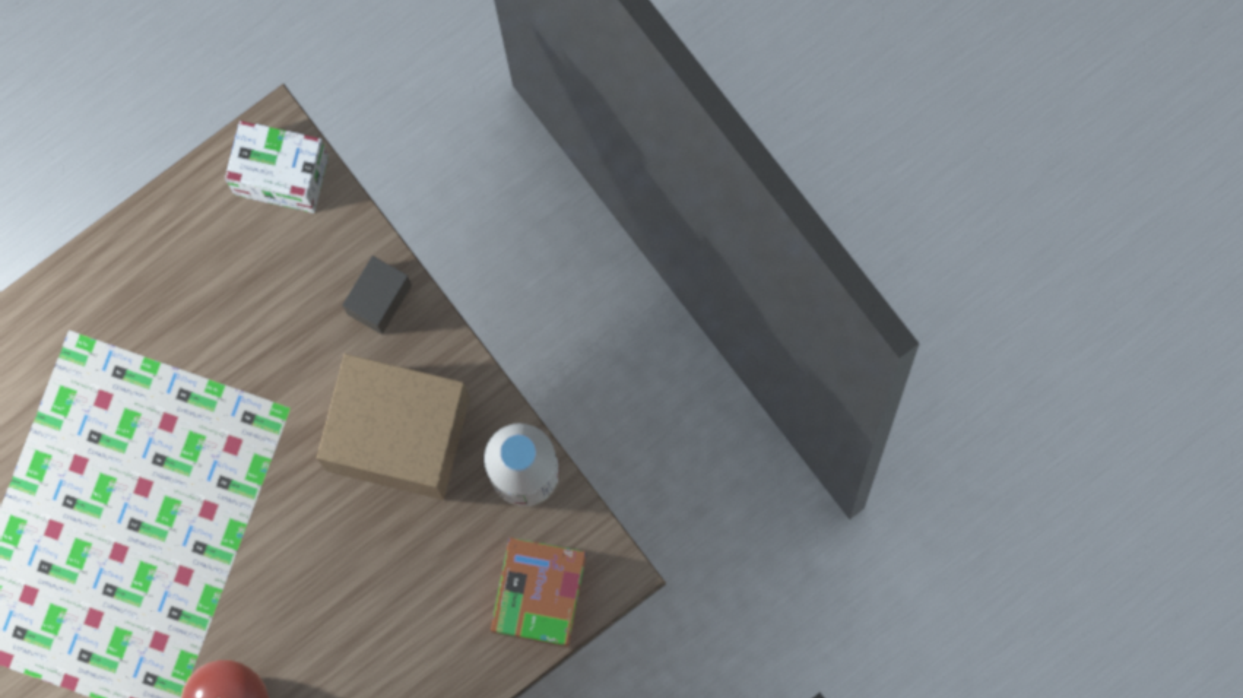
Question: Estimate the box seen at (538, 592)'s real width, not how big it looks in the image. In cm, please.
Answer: 7 cm

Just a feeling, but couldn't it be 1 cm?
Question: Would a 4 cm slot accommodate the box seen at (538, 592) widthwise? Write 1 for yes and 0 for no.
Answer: 0

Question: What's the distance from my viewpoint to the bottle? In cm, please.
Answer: 339 cm

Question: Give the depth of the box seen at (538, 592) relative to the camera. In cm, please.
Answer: 348 cm

